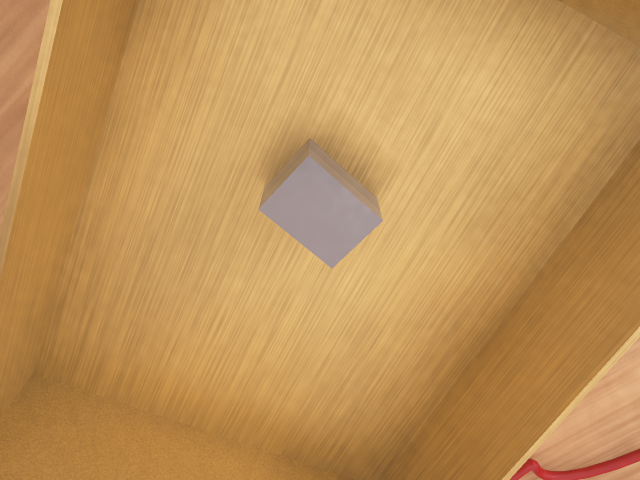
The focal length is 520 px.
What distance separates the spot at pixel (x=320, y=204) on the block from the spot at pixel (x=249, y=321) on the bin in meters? 0.082
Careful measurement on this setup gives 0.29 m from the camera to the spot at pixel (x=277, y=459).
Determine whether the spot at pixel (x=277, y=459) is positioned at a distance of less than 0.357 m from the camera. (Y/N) Y
